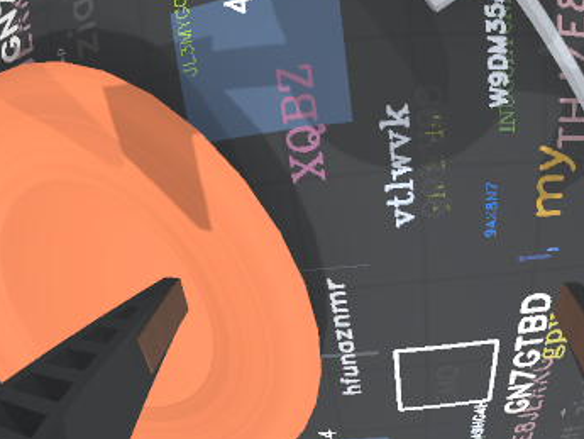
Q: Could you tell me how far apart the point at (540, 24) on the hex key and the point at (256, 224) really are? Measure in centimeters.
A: about 10.1 cm
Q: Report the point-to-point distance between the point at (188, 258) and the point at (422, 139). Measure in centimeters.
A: about 8.7 cm
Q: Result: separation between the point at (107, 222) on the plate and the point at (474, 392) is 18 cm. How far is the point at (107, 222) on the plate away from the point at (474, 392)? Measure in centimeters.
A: 18 cm
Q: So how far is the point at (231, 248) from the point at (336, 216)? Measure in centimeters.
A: about 3.8 cm
